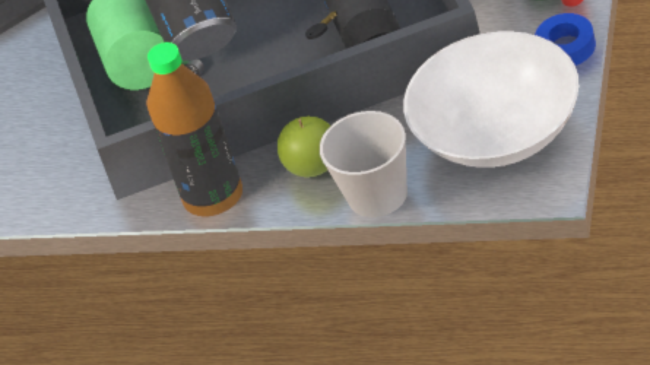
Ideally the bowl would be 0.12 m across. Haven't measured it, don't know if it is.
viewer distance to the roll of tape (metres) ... 3.06
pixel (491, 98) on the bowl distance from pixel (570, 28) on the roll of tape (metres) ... 0.12
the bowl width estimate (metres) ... 0.17
